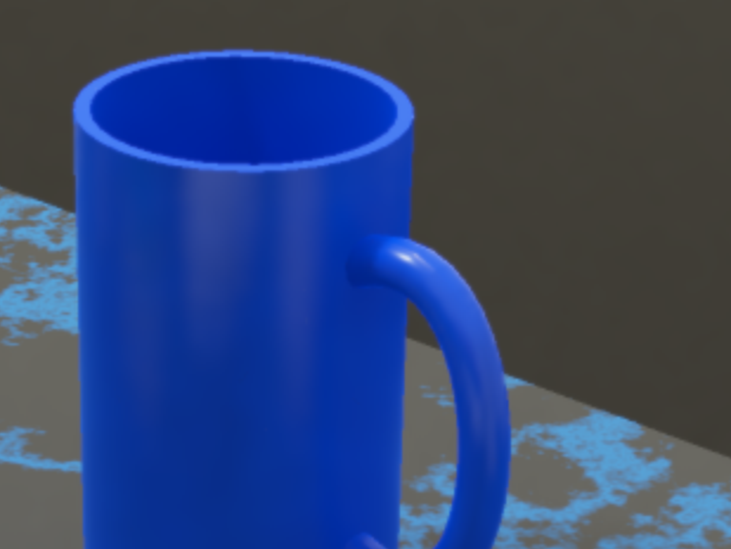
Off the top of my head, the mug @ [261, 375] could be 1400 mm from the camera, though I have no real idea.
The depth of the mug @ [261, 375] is 521 mm.
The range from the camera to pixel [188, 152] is 567 mm.
